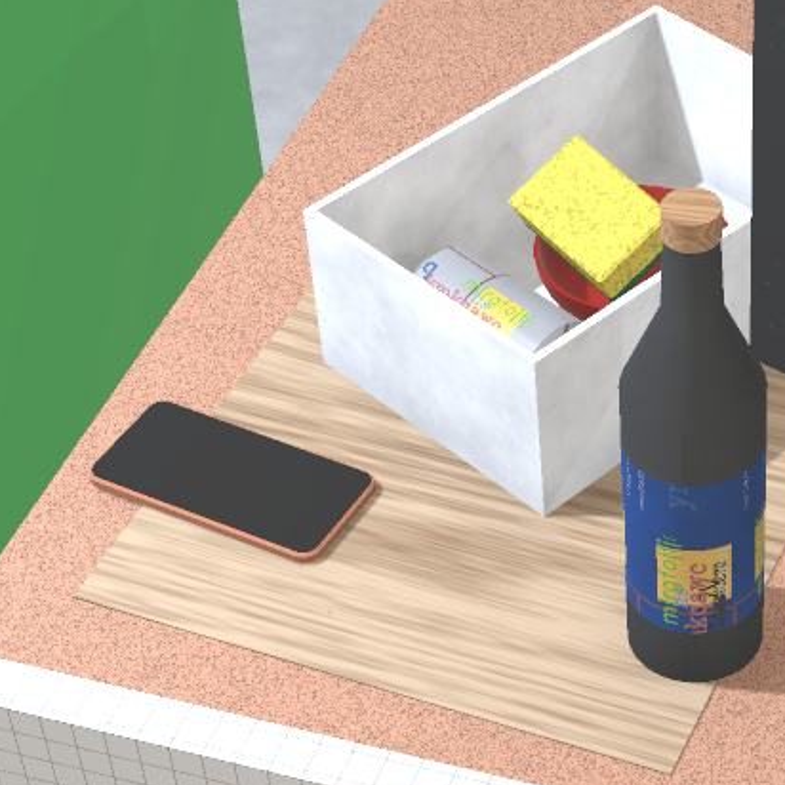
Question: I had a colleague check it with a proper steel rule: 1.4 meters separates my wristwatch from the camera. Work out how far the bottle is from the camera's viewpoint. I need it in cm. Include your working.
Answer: Physical span ≈ 7.3 cm
Opposite edges: (622, 434), (764, 434)
Span in the image = 764 - 622 = 142 px
Focal length ≈ 2570 px
Distance from the camera = focal length * physical span / span in the image = 2570 * 7.3 / 142 = 132.1 cm
